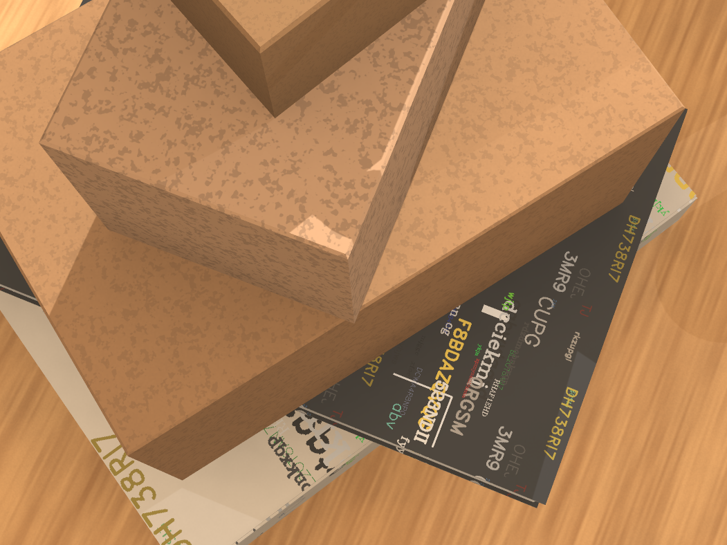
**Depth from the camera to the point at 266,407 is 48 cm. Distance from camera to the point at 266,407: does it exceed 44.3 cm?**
yes

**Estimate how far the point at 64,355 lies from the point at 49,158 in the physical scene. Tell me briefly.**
Straight line: 16 cm.

